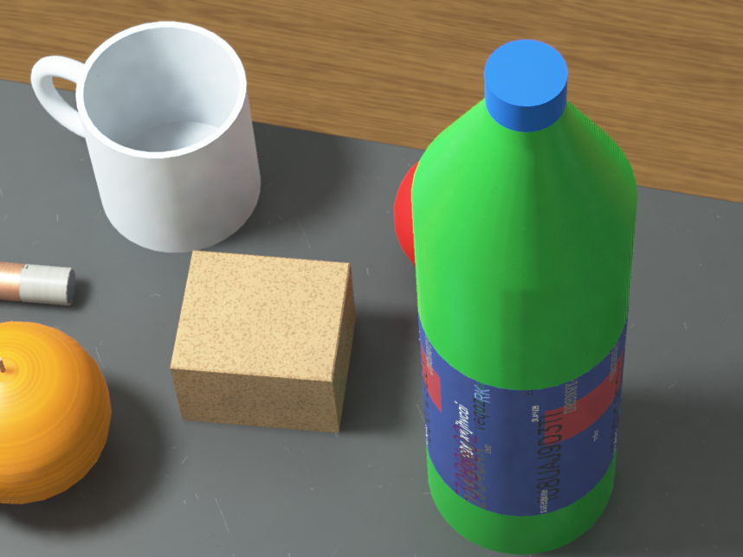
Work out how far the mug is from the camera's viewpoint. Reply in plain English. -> It's roughly 1226 mm from the lens.
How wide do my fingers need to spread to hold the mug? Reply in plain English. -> About 80 mm.
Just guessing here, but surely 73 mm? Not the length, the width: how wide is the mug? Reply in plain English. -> Probably around 80 mm.
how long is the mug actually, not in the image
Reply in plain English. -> I'd put the mug at 113 mm.
